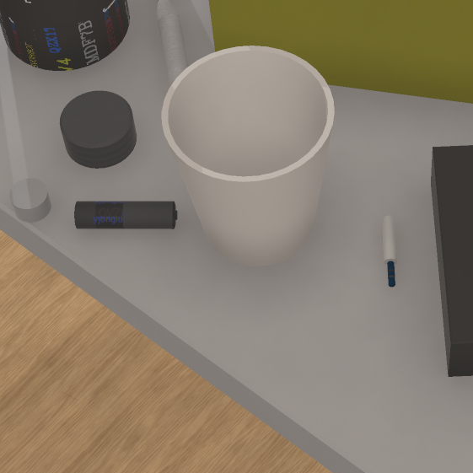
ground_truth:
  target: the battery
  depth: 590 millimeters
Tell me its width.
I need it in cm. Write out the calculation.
Distance from the camera: about 59.0 cm, as given
Endpoints: (126, 201), (126, 228)
Apparent span = 228 - 201 = 27 px
Focal length: about 1620 px
Actual span = distance from the camera * apparent span / focal length = 59.0 * 27 / 1620 = 1.0 cm
